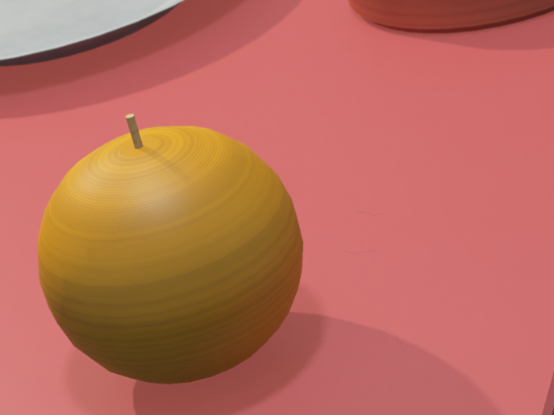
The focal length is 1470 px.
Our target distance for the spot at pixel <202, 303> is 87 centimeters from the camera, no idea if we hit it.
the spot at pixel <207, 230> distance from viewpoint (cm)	40
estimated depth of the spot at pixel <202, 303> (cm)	40
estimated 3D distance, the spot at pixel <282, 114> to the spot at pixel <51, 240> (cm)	20
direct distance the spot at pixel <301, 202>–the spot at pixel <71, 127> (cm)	15
